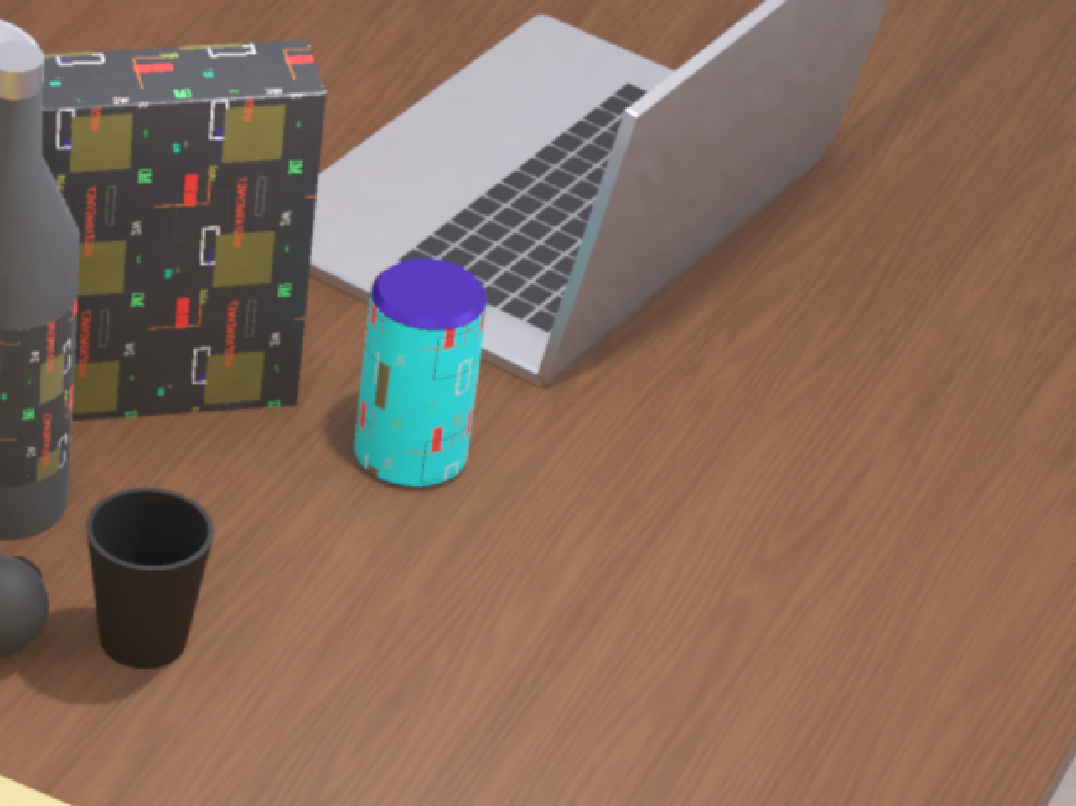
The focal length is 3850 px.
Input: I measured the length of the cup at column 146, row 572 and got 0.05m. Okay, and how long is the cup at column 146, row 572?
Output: 0.05m
